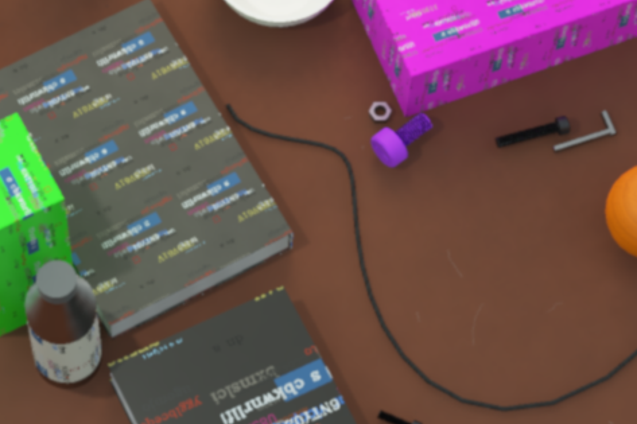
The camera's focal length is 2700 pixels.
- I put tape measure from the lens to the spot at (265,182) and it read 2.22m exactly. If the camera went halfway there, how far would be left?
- 1.11m
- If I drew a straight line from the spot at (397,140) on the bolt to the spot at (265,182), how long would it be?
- around 0.11m
